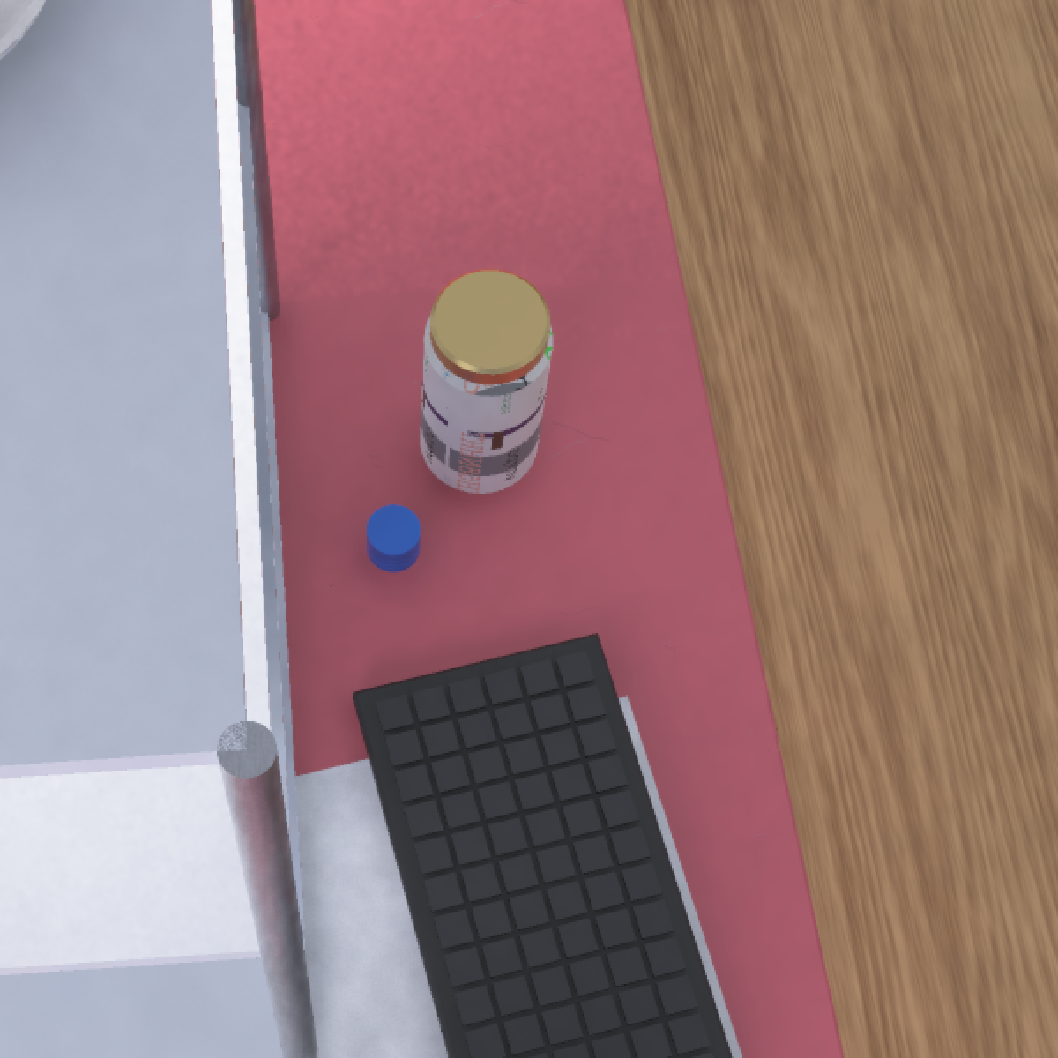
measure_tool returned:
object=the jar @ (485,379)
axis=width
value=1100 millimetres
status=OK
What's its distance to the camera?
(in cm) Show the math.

1100 millimetres can't be right, so I'll go by the picture.
Actual span ≈ 6.0 cm
Edges: (424, 379), (546, 384)
Span in pixels = √((546 - 424)² + (384 - 379)²) = 122 px
Focal length ≈ 2200 px
Distance from the camera = focal length × actual span / span in pixels = 2200 × 6.0 / 122 = 108.2 cm
